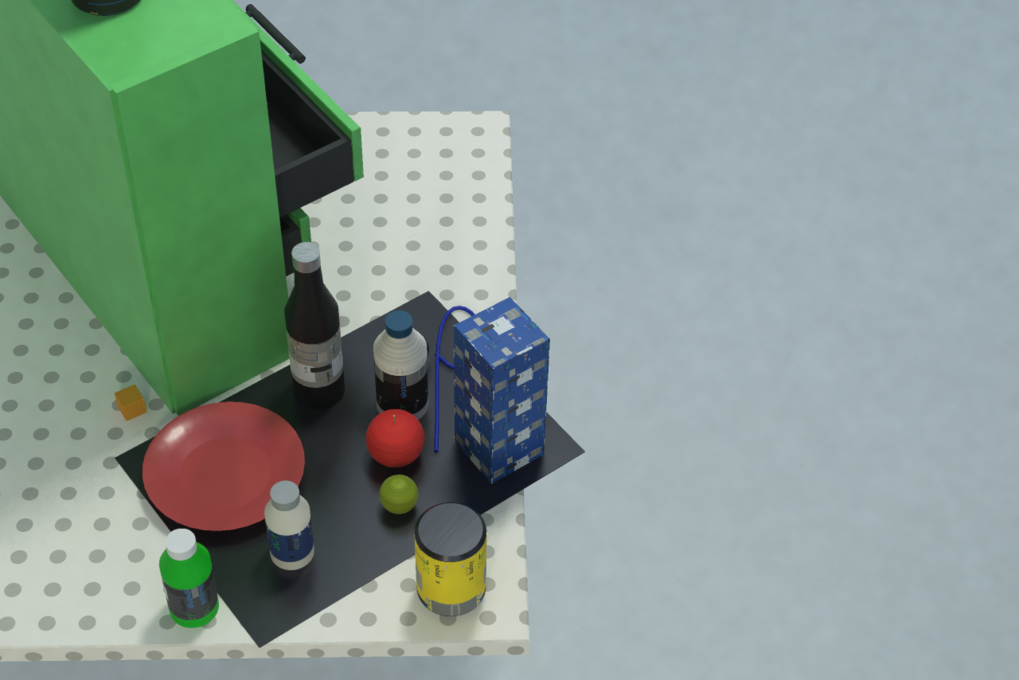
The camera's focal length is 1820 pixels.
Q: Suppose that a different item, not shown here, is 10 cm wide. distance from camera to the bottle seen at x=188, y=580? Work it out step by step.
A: Actual size ≈ 5.2 cm
Opposite edges: (162, 583), (213, 573)
Apparent size = √((213 - 162)² + (583 - 573)²) = 52 px
Depth = focal length × actual size / apparent size = 1820 × 5.2 / 52 = 182.0 cm
